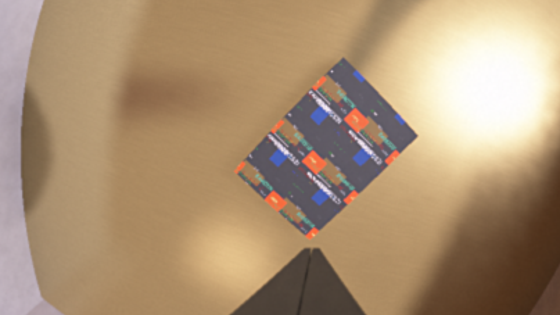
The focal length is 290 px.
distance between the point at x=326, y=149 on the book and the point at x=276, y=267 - 19.7 cm
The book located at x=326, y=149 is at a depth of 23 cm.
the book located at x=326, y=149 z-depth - 23 cm
